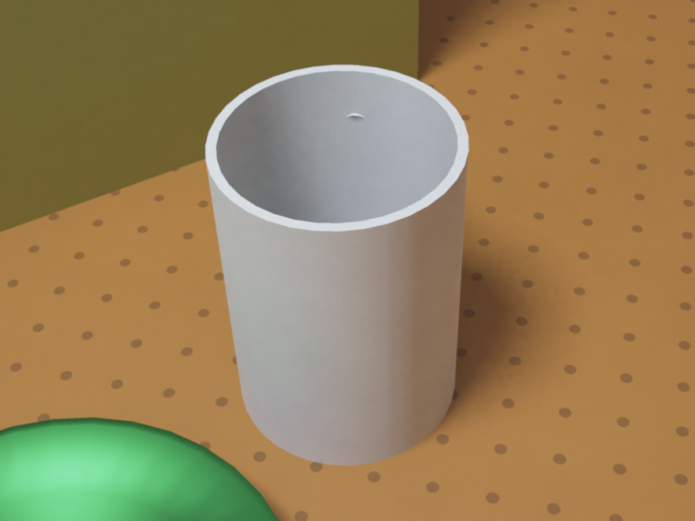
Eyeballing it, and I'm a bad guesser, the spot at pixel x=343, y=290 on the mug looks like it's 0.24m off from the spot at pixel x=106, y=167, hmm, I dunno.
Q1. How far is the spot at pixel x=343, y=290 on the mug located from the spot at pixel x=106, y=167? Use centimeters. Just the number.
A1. 18.4

